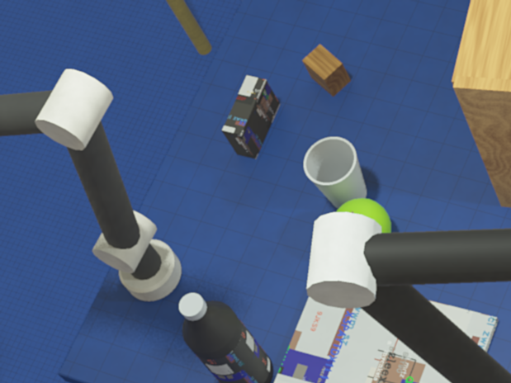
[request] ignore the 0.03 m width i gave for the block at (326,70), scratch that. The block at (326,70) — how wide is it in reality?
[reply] Roughly 0.04 m.
